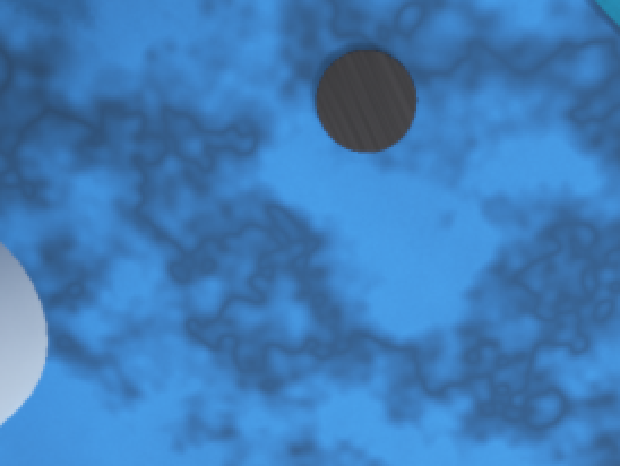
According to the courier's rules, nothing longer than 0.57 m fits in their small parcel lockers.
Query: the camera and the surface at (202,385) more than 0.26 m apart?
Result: Nope
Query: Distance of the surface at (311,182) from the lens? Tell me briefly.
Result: The distance between the lens and the surface at (311,182) is 0.19 m.
